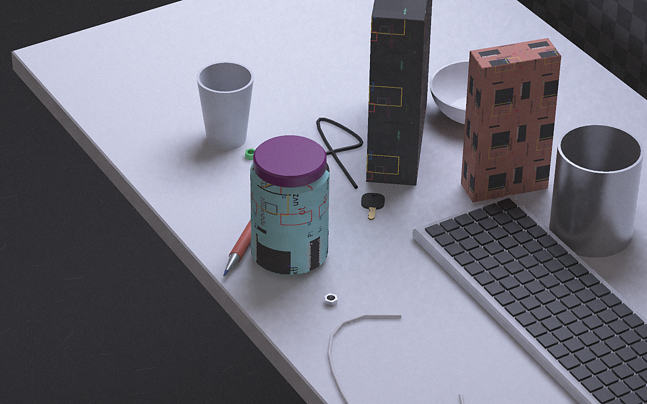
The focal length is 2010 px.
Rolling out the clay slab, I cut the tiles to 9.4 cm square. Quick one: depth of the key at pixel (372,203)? About 225 cm.
